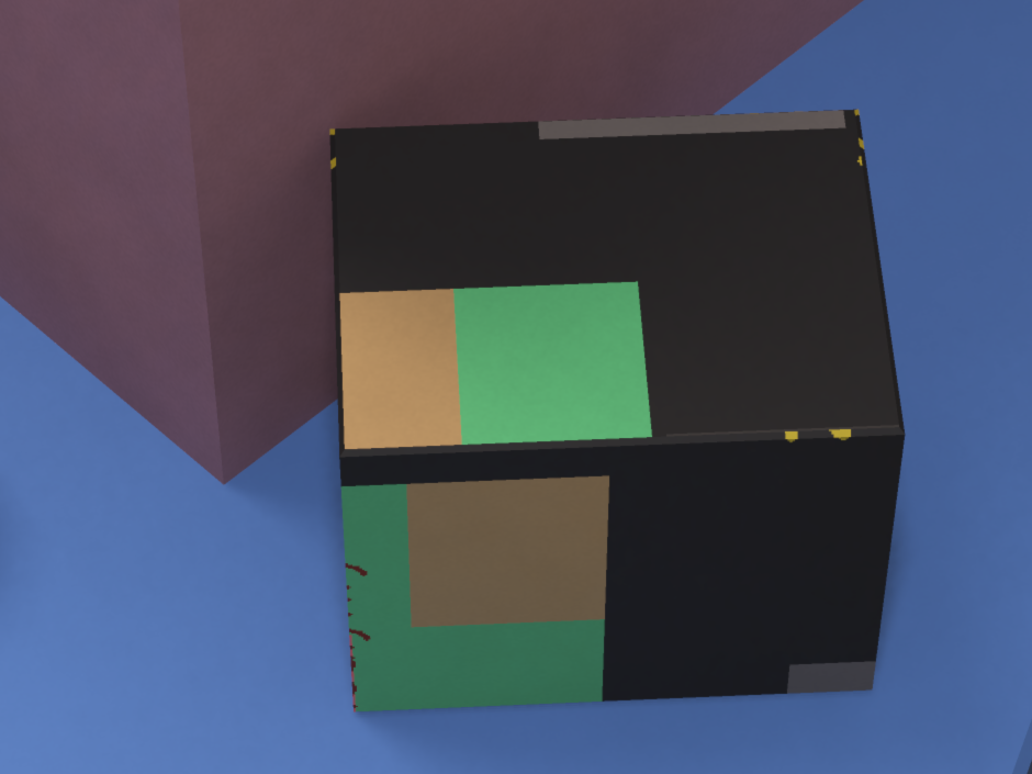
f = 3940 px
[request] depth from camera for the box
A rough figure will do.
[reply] Somewhere near 0.57 metres.
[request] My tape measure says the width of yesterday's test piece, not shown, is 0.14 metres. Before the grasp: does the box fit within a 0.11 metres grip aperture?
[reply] yes
